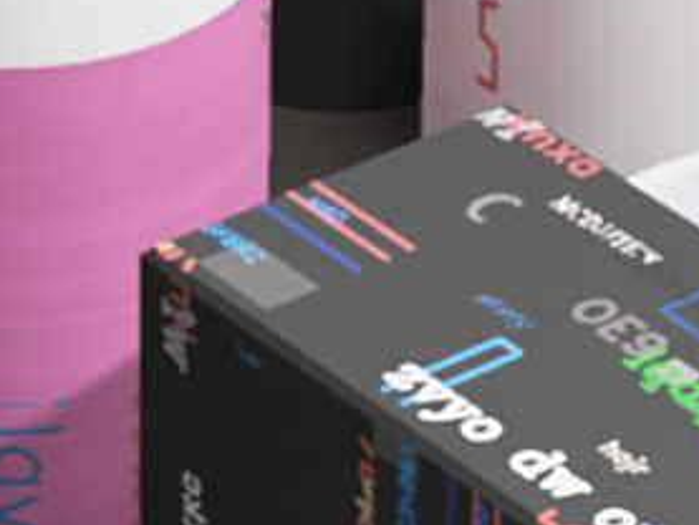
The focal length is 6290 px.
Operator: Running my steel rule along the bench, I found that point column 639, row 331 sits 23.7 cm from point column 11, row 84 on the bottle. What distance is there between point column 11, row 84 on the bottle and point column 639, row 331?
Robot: 23.7 cm
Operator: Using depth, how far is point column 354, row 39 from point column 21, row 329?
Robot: approx. 14.8 cm
